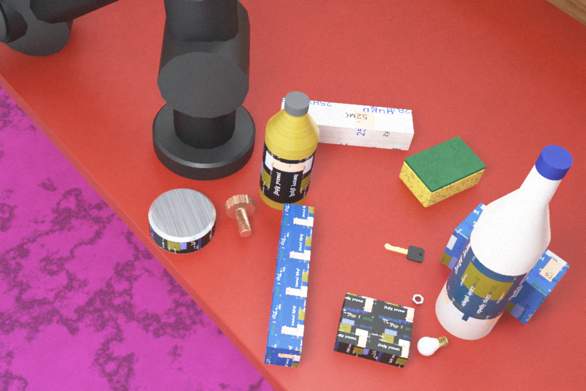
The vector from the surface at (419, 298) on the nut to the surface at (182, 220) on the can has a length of 31.5cm.
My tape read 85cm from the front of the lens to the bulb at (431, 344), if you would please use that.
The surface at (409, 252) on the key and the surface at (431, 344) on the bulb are 13.9cm apart.
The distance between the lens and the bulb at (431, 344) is 85cm.
